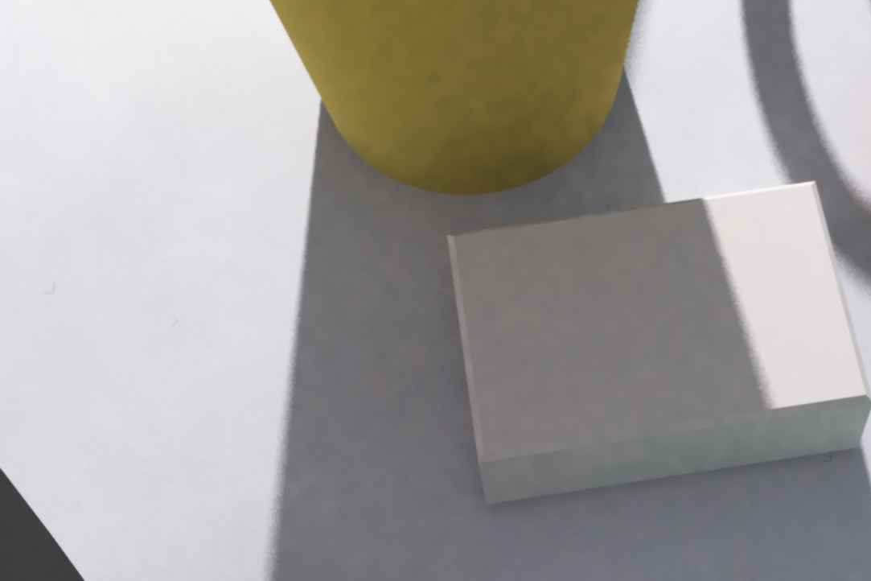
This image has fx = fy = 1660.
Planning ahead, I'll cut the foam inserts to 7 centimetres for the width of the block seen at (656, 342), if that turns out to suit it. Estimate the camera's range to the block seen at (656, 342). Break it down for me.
Real size ≈ 6.9 cm
Endpoints: (466, 369), (848, 311)
Size in the image = √((848 - 466)² + (369 - 311)²) = 386 px
Depth = focal length · real size / size in the image = 1660 · 6.9 / 386 = 29.7 cm
